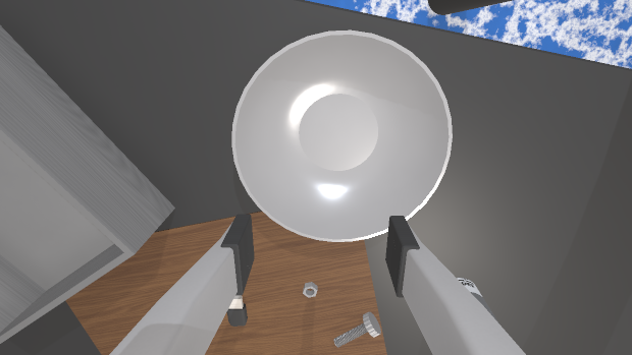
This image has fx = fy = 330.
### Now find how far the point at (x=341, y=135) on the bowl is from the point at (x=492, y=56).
Around 6.2 in

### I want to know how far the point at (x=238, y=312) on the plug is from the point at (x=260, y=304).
Around 1.1 in

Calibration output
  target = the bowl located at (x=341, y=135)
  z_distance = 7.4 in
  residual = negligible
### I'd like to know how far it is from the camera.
7.4 in

